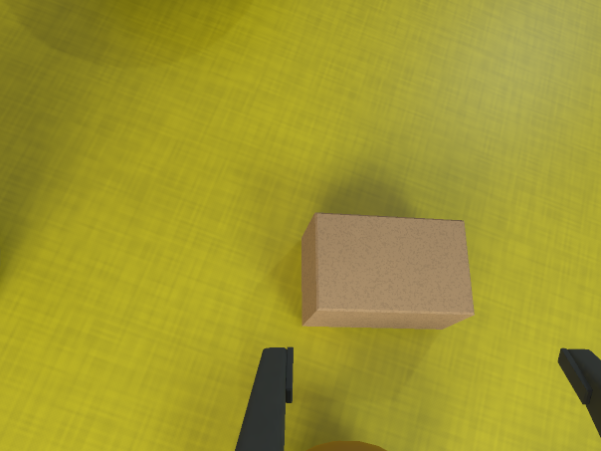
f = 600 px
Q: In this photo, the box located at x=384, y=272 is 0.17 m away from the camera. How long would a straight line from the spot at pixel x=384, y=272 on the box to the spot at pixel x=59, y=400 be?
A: Approx. 0.098 m
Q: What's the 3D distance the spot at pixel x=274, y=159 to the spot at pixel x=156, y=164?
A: Approx. 0.039 m
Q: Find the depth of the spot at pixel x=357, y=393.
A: Approx. 0.182 m
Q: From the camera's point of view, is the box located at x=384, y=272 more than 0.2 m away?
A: No
